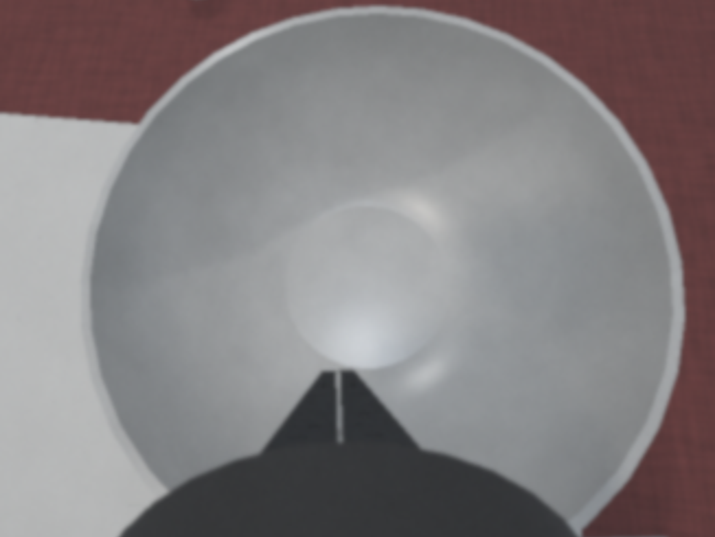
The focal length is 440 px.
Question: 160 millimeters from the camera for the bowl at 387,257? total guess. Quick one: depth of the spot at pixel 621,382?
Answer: 143 millimeters.

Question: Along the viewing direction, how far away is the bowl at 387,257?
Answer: 205 millimeters.

